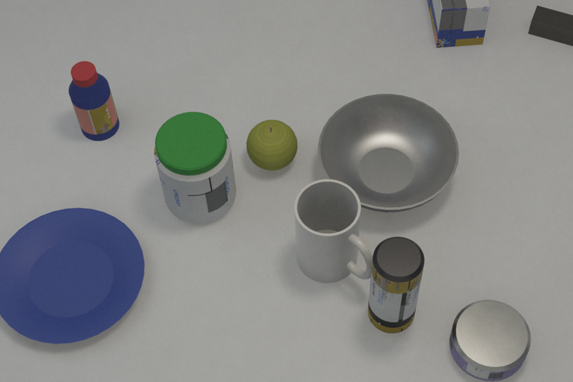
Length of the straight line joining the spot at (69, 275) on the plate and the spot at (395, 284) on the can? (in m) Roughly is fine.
approx 0.39 meters
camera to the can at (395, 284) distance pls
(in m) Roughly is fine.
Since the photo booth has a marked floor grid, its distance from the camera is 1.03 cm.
I think there's been a mix-up: it looks like 1.03 meters, not 1.03 cm.
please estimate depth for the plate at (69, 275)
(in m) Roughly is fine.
1.18 meters or so.
